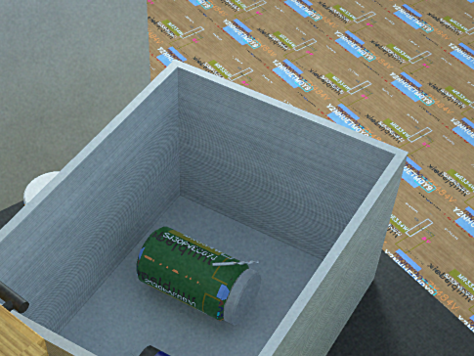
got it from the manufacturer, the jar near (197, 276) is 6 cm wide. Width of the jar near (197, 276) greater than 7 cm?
no
